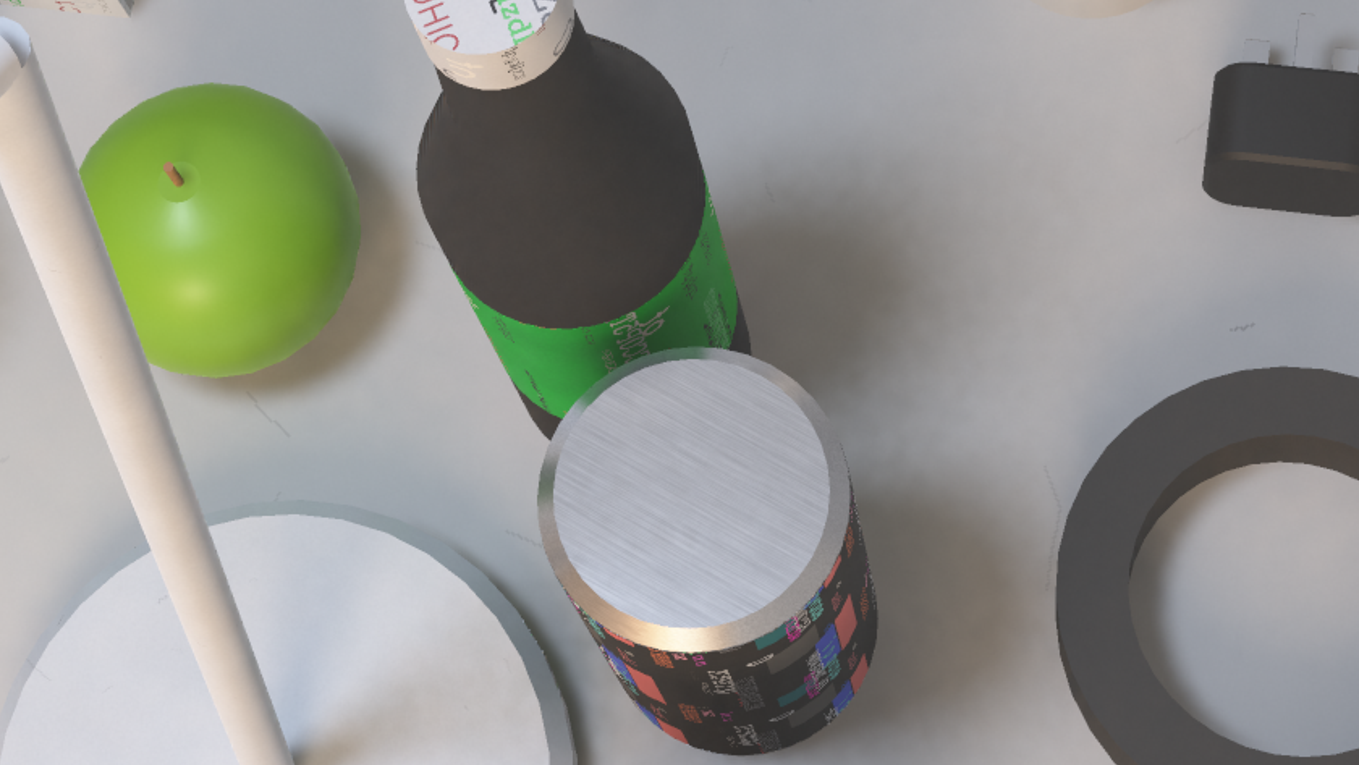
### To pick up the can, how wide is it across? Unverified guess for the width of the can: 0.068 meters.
0.063 meters.

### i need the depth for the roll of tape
0.733 meters.

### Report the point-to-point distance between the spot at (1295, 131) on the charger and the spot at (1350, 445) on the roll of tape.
0.077 meters.

